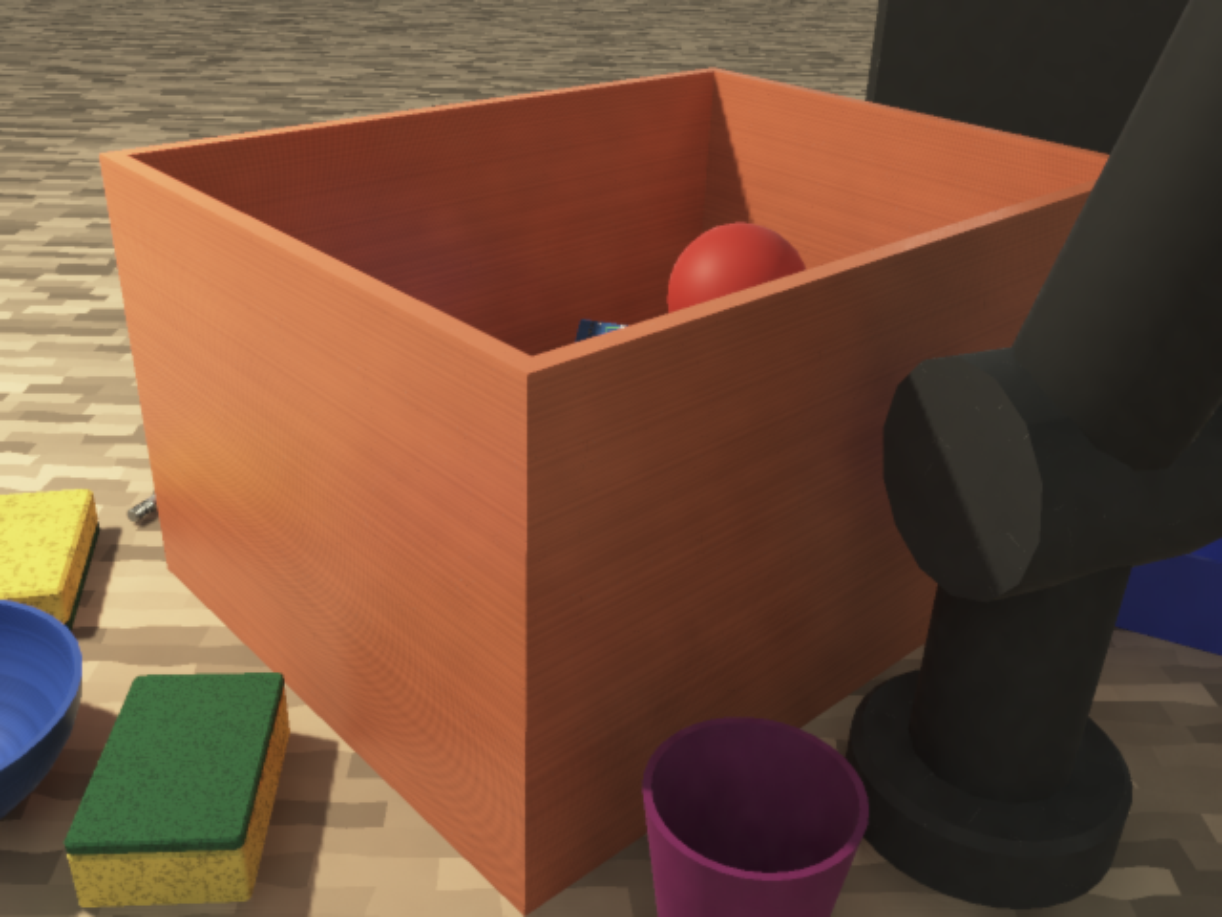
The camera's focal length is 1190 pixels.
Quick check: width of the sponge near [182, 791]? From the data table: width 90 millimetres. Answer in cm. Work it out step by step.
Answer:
Physical size ≈ 9.0 cm (from the question)
There's nothing to calculate: the width is 9.0 cm.
